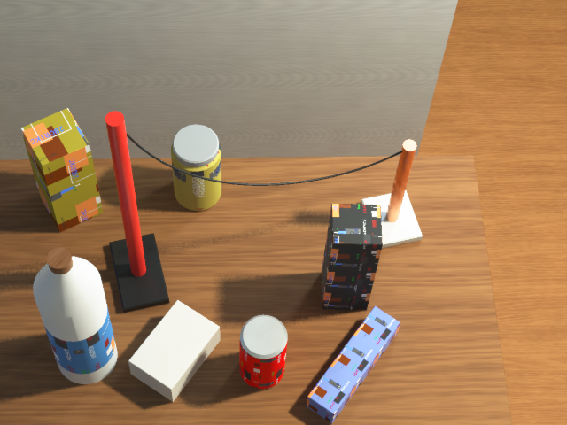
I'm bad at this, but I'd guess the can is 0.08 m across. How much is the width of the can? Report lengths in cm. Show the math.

Depth ~ 155.0 cm
Edge pixels: (240, 351), (285, 353)
Size in pixels = sqrt((285 - 240)**2 + (353 - 351)**2) = 45 px
Focal length ~ 1120 px
Real size = depth * size in pixels / focal length = 155.0 * 45 / 1120 = 6.2 cm
